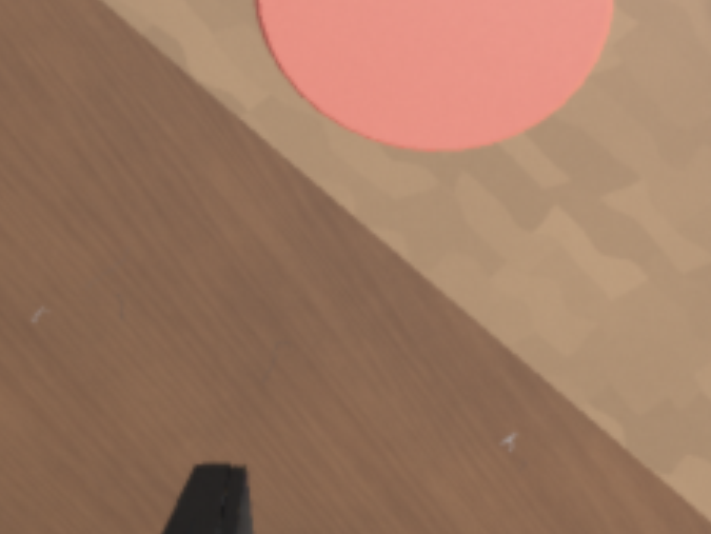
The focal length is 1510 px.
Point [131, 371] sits 37.7 cm from the camera.
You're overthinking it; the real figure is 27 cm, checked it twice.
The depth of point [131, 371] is 27 cm.
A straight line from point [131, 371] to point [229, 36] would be 7 cm long.
